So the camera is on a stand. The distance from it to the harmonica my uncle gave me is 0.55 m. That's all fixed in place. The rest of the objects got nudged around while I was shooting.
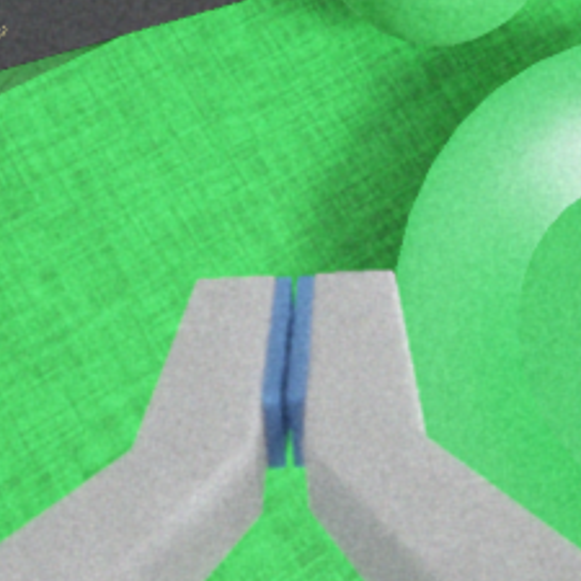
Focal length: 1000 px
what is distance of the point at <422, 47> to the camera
0.253 m
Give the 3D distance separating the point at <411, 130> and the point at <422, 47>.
0.023 m
